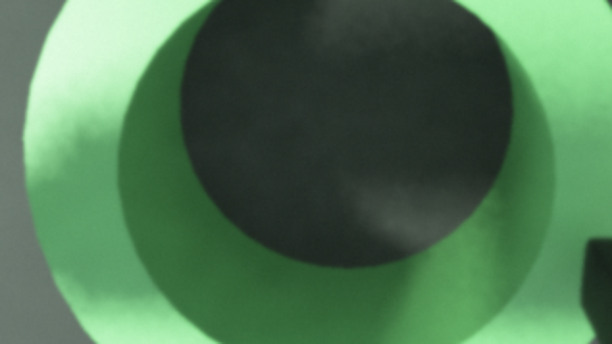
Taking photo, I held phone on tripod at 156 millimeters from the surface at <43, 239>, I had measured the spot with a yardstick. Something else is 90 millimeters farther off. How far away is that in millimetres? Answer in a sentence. That would be 246 millimeters.
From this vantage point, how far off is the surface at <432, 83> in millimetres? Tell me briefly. 190 millimeters from the camera.
